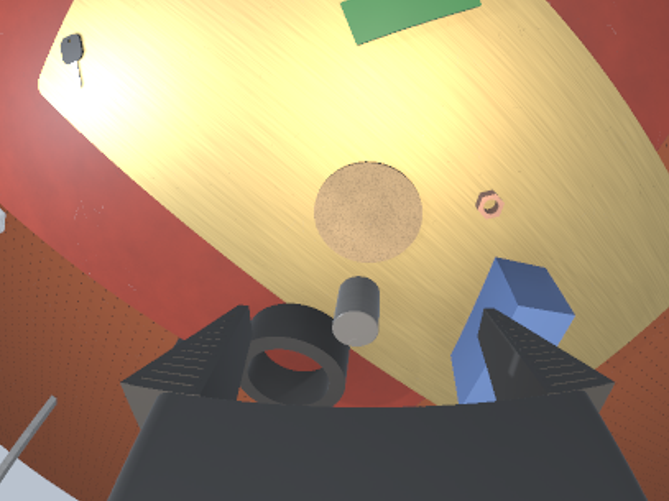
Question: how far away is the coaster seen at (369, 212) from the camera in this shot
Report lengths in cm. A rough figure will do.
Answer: 31

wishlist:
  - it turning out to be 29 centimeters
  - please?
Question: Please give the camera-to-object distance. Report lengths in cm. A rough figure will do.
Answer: 31

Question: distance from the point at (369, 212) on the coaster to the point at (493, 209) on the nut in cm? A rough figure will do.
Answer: 10

